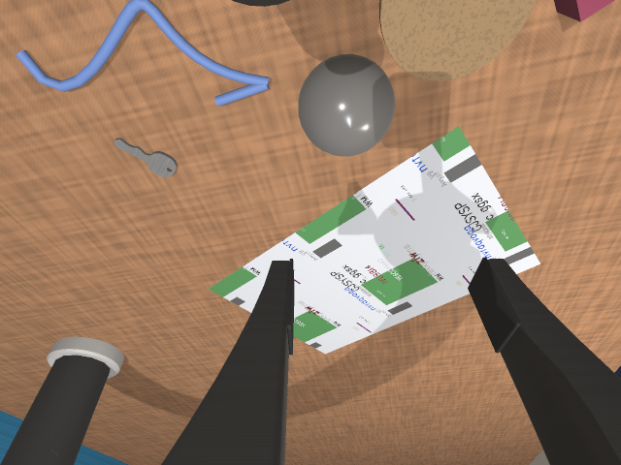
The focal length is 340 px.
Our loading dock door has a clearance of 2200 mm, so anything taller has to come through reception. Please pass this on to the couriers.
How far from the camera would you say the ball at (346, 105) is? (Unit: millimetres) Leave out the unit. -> 184
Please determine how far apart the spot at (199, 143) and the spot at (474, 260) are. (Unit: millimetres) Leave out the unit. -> 293
